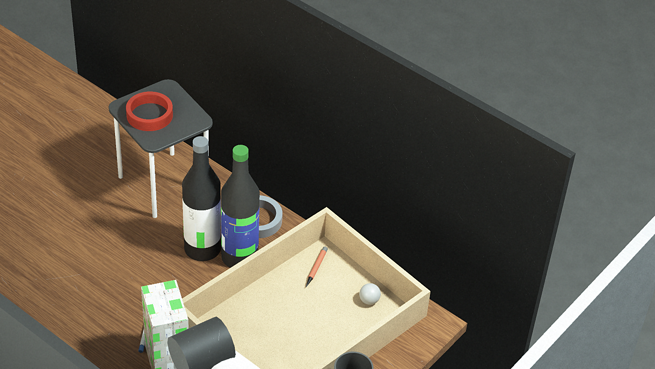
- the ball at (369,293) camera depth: 2.79 metres
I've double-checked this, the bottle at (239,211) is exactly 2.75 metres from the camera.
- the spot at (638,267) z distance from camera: 2.24 metres
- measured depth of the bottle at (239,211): 2.75 metres
